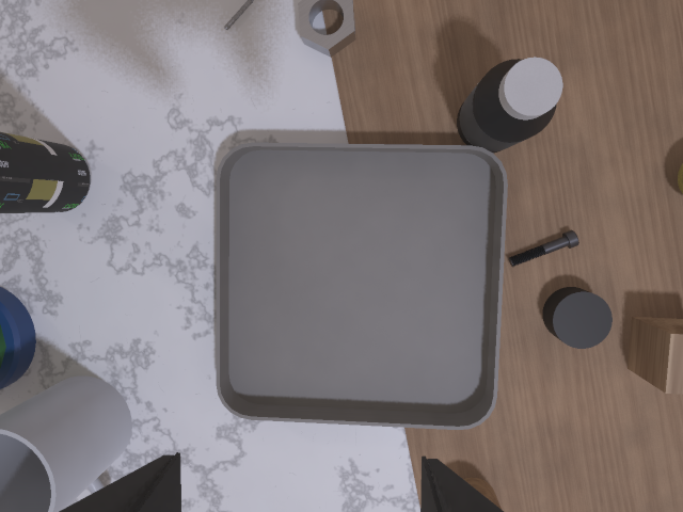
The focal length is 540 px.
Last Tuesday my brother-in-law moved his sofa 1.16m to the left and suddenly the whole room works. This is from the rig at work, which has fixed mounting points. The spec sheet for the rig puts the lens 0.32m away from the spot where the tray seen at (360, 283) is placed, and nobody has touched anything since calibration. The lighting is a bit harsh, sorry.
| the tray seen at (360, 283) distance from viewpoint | 0.32m |
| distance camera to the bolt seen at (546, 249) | 0.31m |
